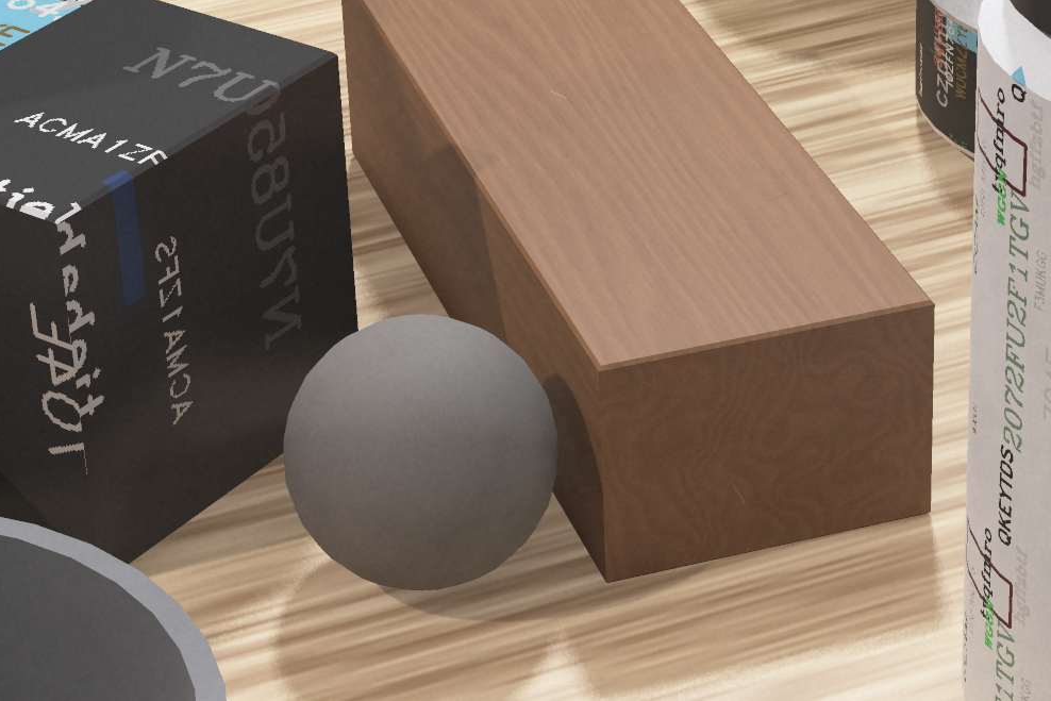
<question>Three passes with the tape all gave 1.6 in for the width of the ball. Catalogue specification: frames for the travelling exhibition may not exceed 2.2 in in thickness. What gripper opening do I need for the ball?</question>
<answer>1.6 in</answer>
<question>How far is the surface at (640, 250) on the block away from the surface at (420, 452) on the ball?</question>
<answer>approximately 2.2 in</answer>
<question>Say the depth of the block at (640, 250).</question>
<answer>approximately 21.2 in</answer>
